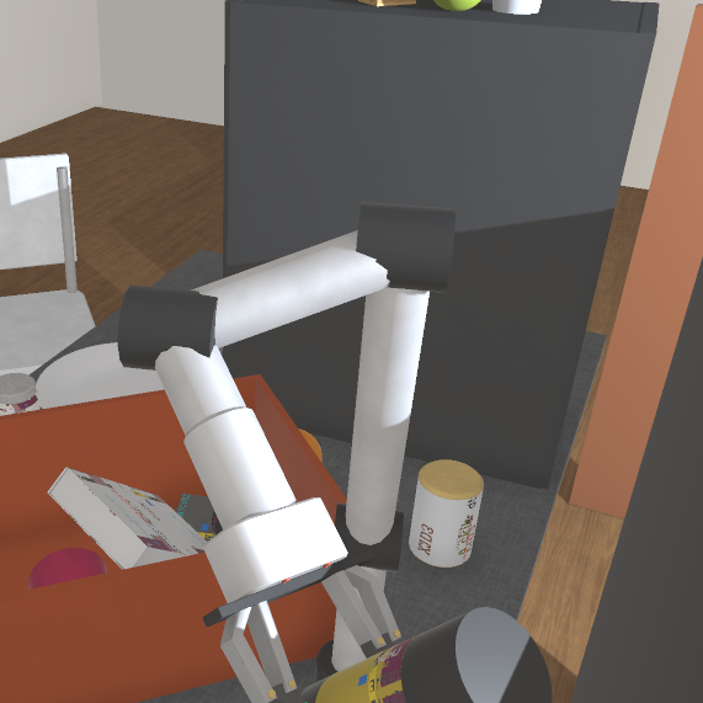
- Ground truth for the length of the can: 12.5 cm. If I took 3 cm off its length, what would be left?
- 9.5 cm
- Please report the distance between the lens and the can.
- 103.7 cm
